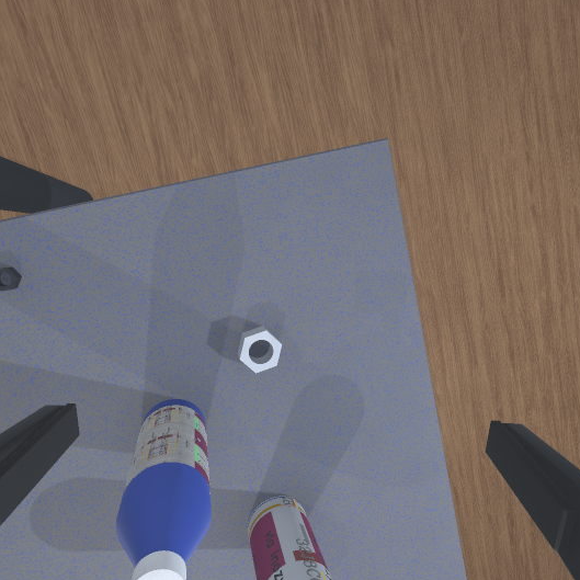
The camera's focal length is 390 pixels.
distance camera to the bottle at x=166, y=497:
10.1in
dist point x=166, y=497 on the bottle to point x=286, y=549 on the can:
6.5in
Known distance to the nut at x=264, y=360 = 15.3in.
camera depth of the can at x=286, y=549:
13.9in
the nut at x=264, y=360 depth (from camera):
15.3in
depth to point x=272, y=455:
16.5in
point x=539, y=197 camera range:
58.1in
